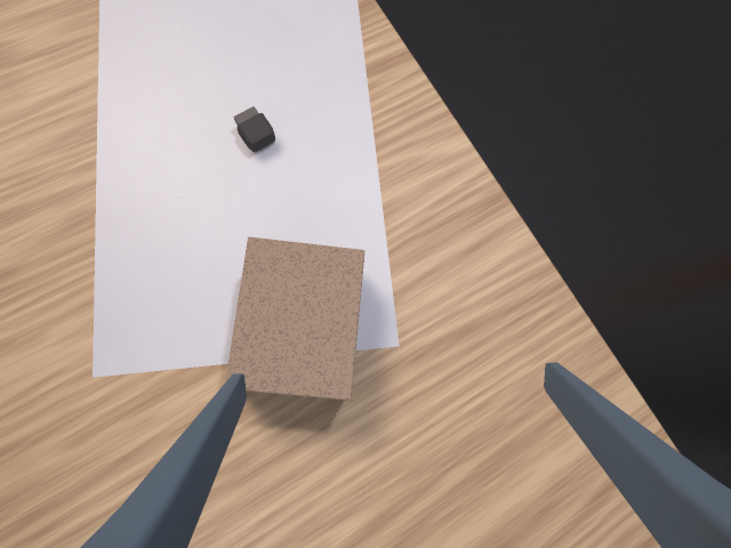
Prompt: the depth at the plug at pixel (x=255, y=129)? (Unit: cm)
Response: 42 cm.

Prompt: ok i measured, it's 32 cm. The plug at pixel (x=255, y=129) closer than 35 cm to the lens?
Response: Yes.

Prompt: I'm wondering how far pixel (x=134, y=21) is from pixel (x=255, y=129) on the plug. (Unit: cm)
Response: 13 cm.

